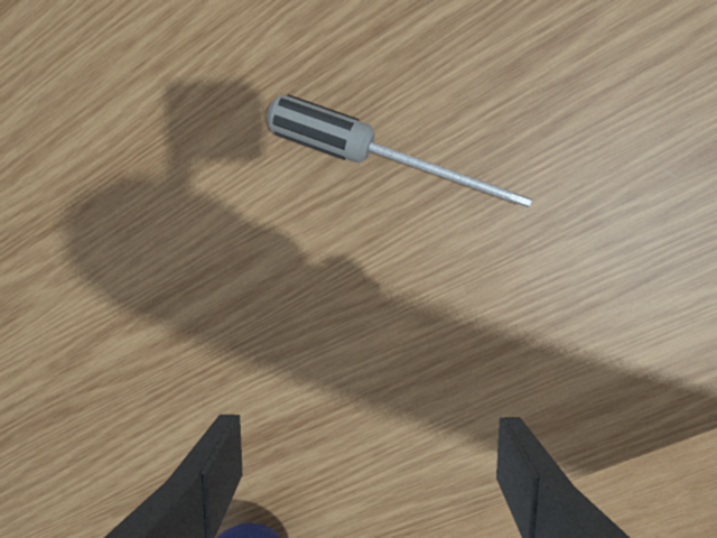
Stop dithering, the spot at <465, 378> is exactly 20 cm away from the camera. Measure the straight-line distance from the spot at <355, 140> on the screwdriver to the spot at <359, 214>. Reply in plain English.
I get 3.2 cm.
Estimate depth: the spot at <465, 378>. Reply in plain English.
It's 20 cm away.
